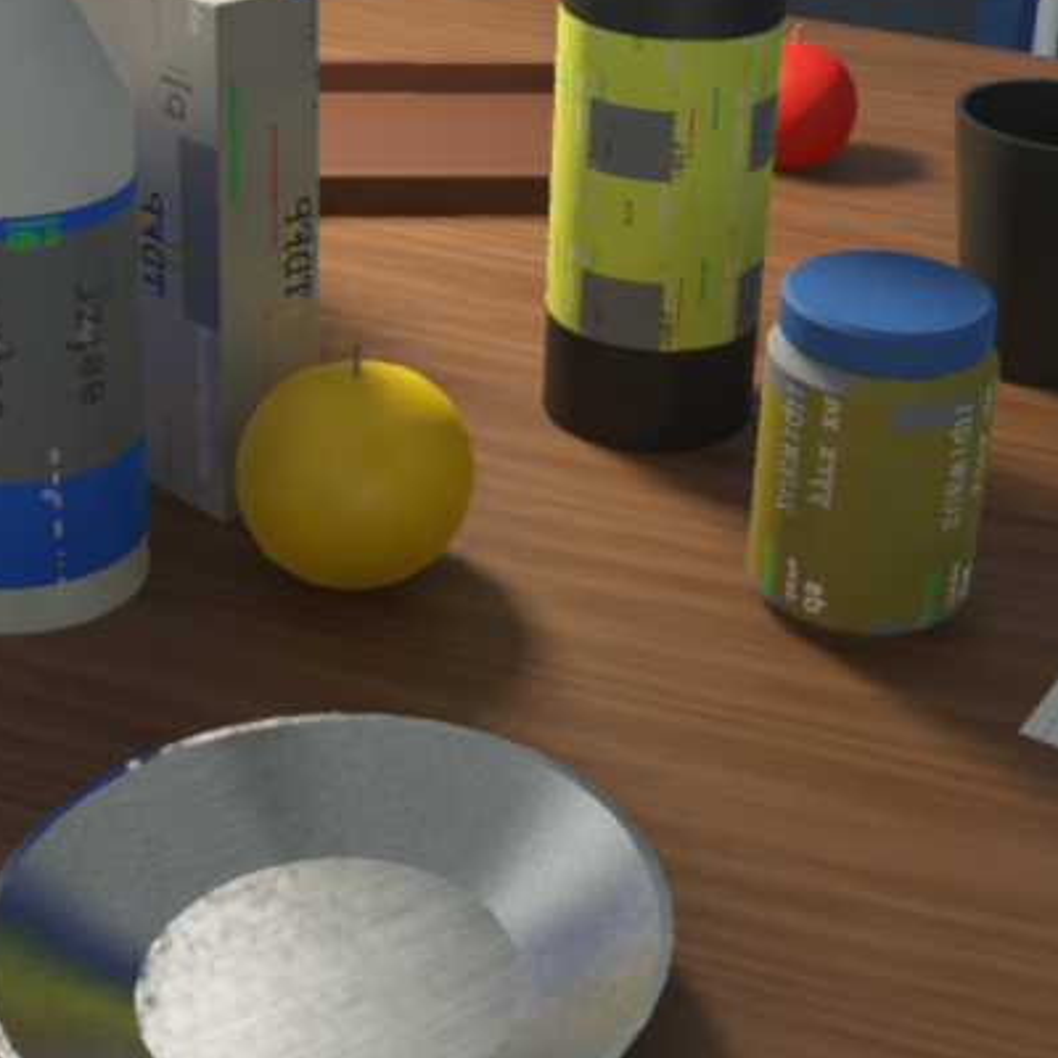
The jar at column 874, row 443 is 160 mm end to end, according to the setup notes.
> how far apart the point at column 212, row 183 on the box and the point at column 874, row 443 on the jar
289 mm
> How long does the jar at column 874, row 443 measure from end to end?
Using the given value, 160 mm.
